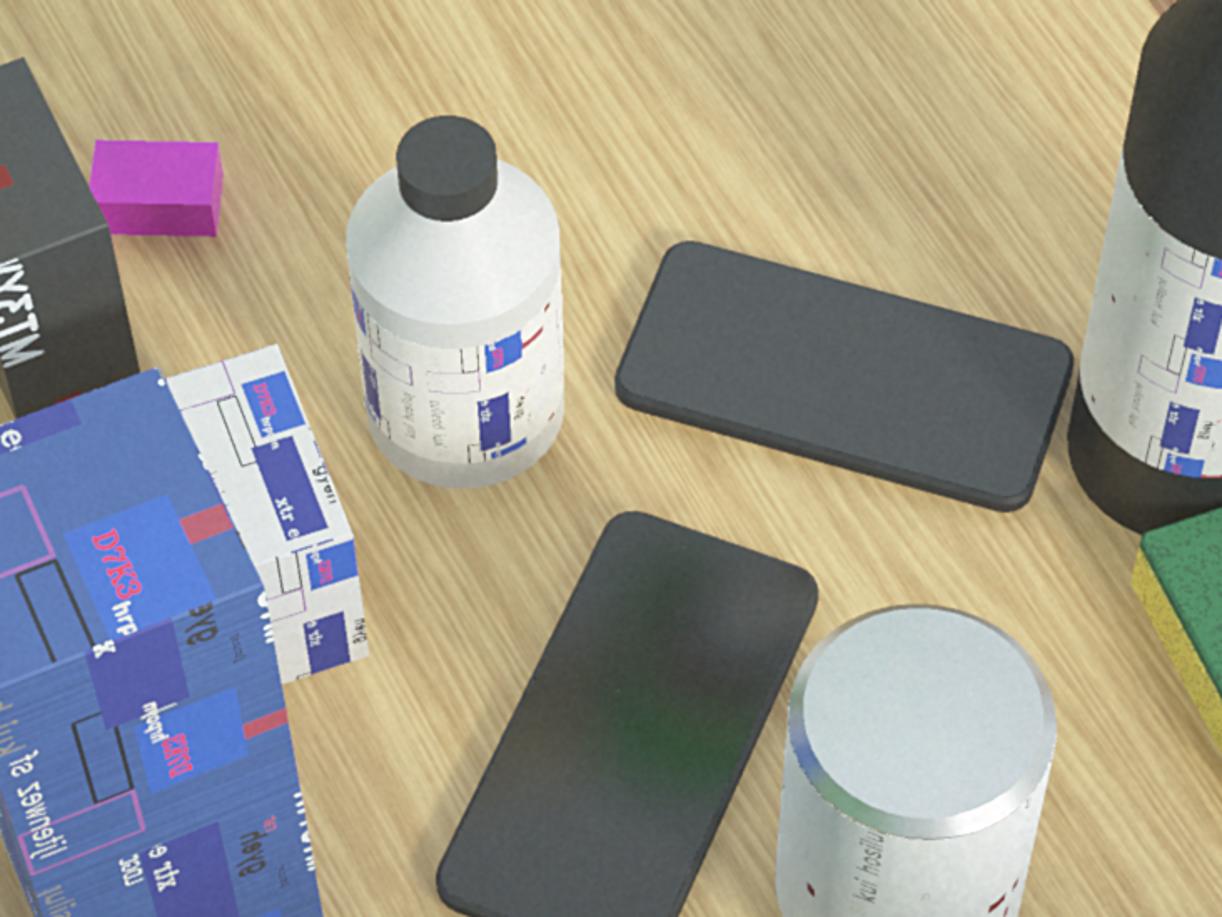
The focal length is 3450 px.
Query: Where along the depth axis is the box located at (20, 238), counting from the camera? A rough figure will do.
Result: Roughly 106 centimeters from the viewpoint.
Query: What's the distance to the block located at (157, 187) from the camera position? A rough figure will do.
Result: About 116 centimeters.
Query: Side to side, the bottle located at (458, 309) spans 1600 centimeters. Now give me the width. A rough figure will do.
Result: It looks closer to 6 centimeters, so I'd double-check that 1600 centimeters.
